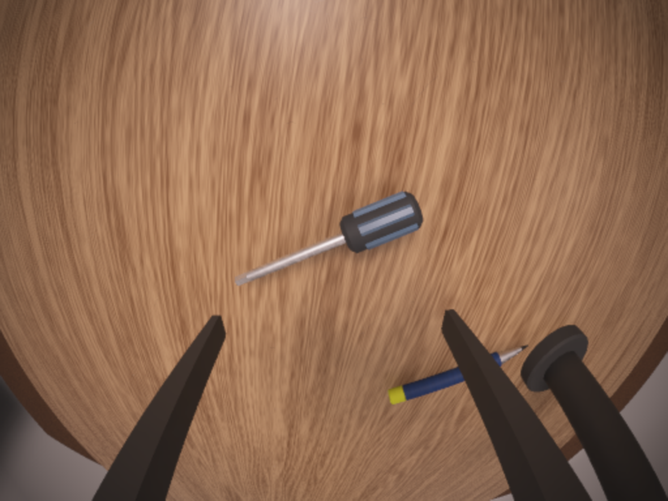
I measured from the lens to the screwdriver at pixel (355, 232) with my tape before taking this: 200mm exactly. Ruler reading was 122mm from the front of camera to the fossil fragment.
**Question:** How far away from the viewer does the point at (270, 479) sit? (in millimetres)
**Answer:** 460mm

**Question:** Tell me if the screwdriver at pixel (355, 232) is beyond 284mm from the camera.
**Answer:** No

